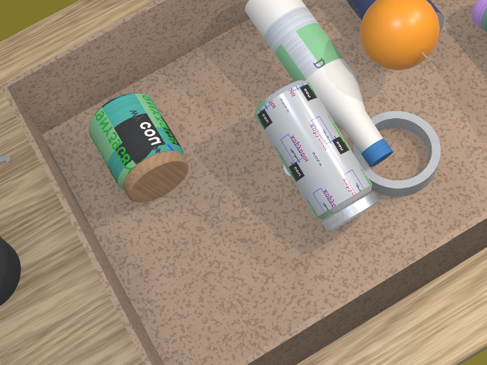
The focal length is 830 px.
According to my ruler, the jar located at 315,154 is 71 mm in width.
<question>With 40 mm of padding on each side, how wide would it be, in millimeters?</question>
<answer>151</answer>
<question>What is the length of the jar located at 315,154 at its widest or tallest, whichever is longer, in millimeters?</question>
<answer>159</answer>
